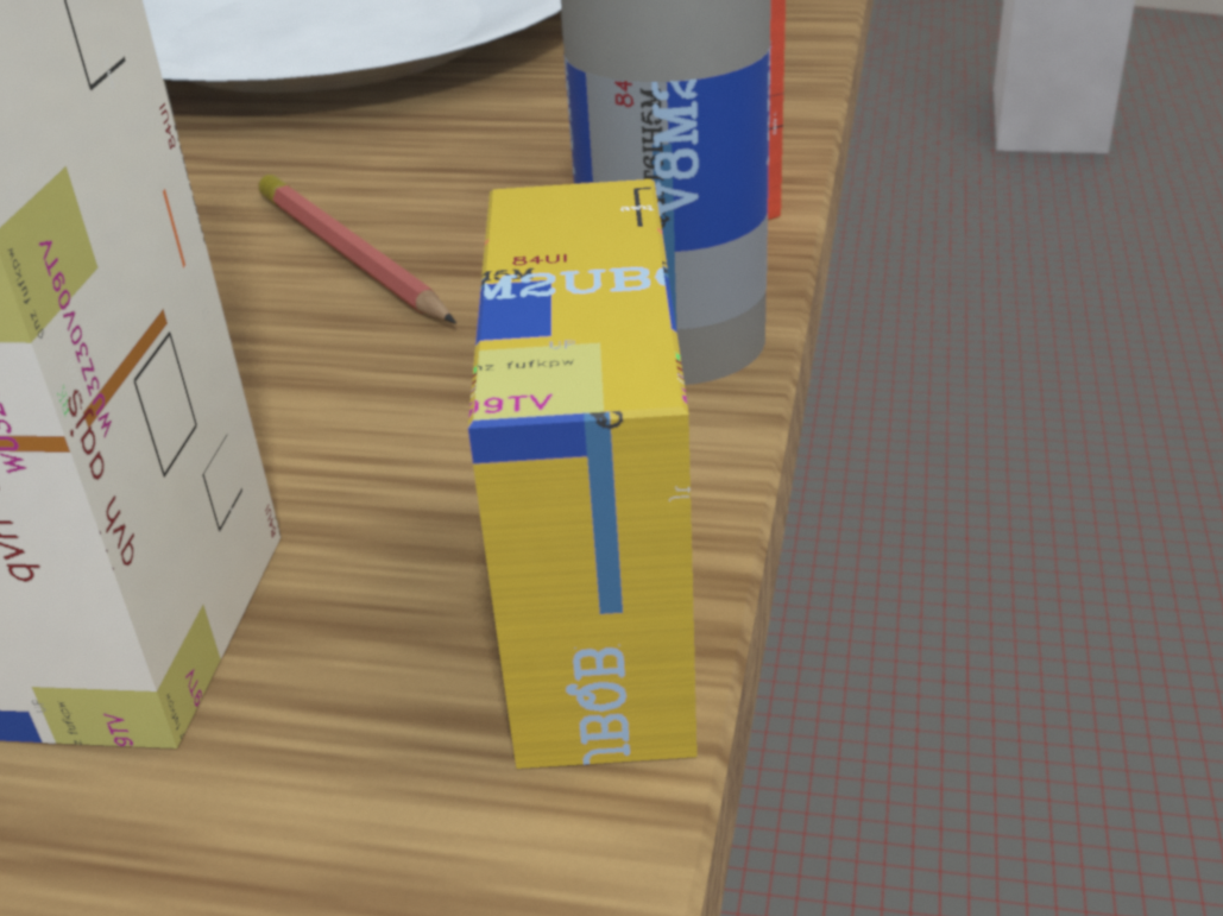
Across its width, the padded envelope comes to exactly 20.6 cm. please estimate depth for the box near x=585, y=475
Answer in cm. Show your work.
True size ~ 3.0 cm
Endpoints: (476, 480), (690, 467)
Size in the image = sqrt((690 - 476)**2 + (480 - 467)**2) = 214 px
Focal length ~ 1360 px
Distance = focal length * true size / size in the image = 1360 * 3.0 / 214 = 19.1 cm
